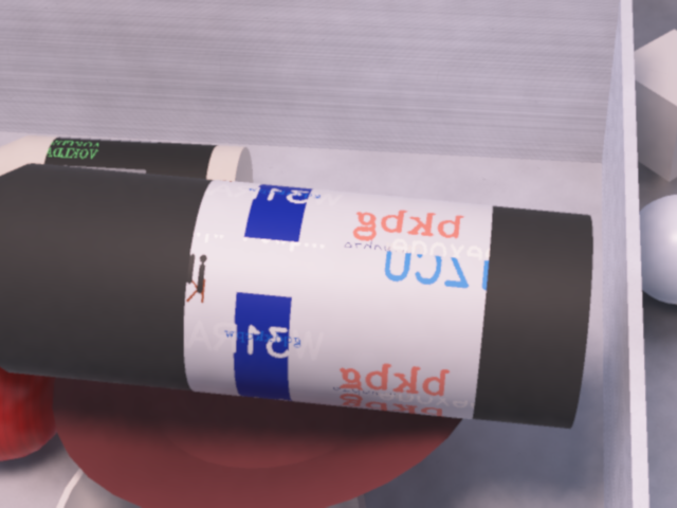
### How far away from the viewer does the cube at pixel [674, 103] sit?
31.6 in.

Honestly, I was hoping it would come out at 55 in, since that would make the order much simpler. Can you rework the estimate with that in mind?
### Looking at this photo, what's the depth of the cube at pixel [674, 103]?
31.6 in.

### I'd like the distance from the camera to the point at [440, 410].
22.9 in.

